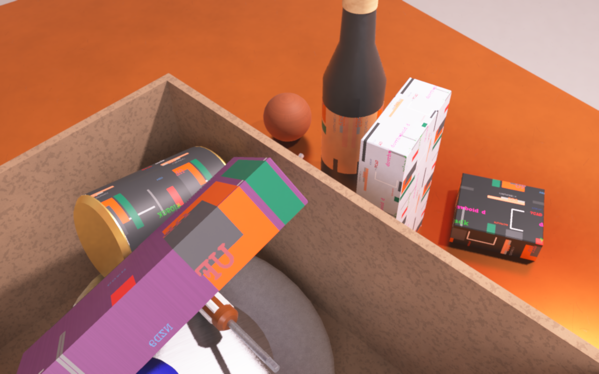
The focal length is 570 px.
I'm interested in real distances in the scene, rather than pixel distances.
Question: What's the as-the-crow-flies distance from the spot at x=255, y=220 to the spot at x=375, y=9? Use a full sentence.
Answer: The 3D distance between the spot at x=255, y=220 and the spot at x=375, y=9 comes to 24.7cm.

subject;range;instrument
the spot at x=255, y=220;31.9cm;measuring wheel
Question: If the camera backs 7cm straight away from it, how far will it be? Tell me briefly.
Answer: That comes to 38.9cm.

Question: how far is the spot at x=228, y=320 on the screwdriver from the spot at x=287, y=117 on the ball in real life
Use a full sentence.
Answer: The straight-line distance between the spot at x=287, y=117 on the ball and the spot at x=228, y=320 on the screwdriver is 27.9cm.

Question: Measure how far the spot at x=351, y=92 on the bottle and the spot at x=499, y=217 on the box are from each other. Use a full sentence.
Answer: A string stretched from the spot at x=351, y=92 on the bottle to the spot at x=499, y=217 on the box would measure 19.5cm.

